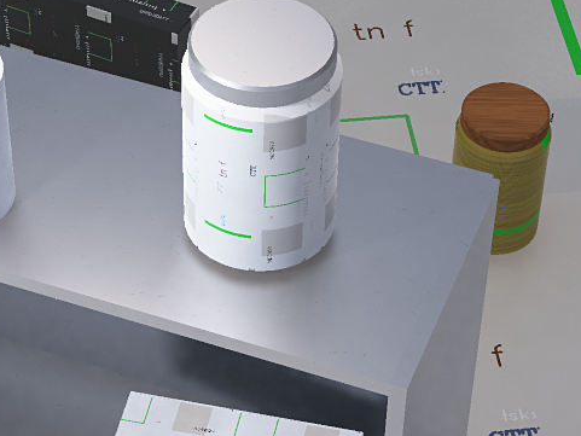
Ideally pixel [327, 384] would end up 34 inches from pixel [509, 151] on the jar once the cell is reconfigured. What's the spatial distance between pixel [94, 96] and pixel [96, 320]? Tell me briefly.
Estimated: 9.3 inches.
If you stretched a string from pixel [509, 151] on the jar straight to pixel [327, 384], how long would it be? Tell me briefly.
Approximately 9.5 inches.
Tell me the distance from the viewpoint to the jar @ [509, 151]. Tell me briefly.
Around 62.4 inches.
